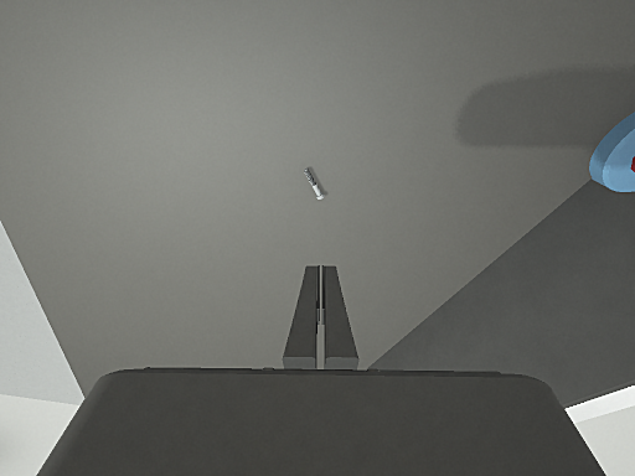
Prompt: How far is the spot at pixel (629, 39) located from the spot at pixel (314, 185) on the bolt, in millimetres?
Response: 292 mm

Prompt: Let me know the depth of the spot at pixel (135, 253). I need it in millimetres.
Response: 376 mm

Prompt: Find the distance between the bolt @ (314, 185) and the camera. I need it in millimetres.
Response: 292 mm

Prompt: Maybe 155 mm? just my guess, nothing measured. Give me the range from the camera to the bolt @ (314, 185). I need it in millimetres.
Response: 292 mm

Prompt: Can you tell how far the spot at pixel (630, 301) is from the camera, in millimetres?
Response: 384 mm

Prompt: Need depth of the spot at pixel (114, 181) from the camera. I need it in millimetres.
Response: 302 mm

